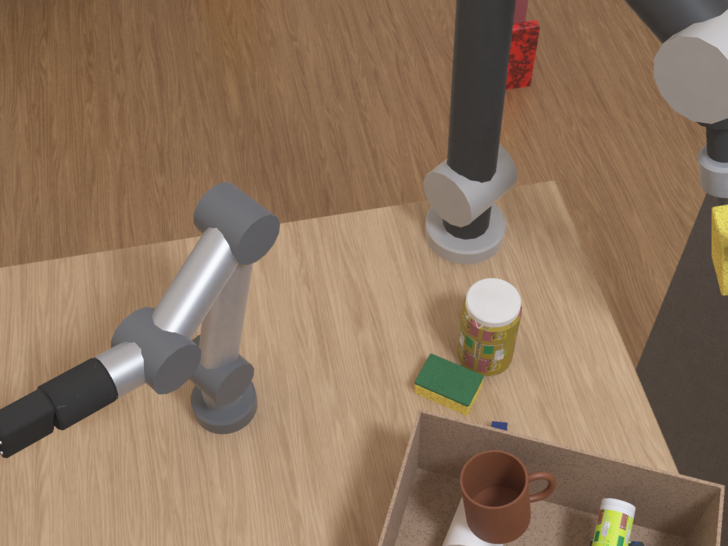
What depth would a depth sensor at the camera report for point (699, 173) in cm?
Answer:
117.2 cm, roughly.
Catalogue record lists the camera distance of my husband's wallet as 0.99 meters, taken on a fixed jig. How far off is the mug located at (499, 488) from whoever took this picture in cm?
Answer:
132.9 cm from the camera.
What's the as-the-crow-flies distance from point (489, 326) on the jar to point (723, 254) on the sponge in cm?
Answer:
It comes to 35.1 cm.
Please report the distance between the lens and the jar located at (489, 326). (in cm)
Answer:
142 cm from the camera.
